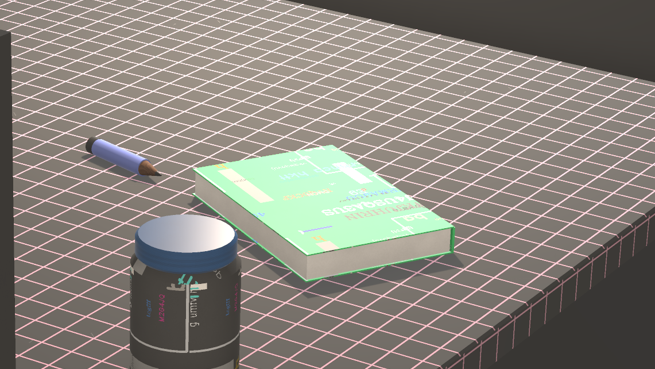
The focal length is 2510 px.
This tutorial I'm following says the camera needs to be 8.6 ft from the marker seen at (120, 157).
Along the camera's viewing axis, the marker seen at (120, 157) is 6.5 ft out.
